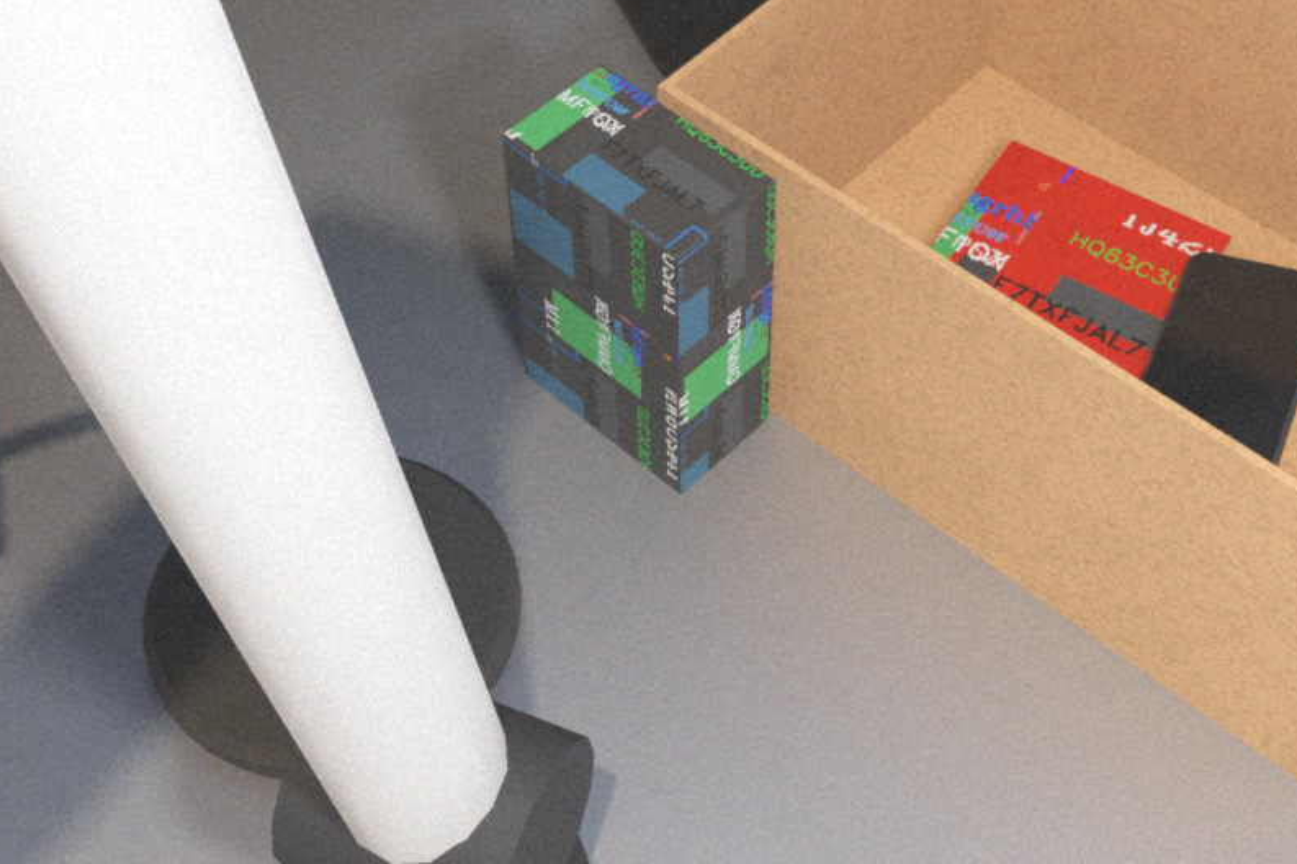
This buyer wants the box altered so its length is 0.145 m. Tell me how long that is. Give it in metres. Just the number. 0.189
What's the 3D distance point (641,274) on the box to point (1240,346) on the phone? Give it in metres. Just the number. 0.301
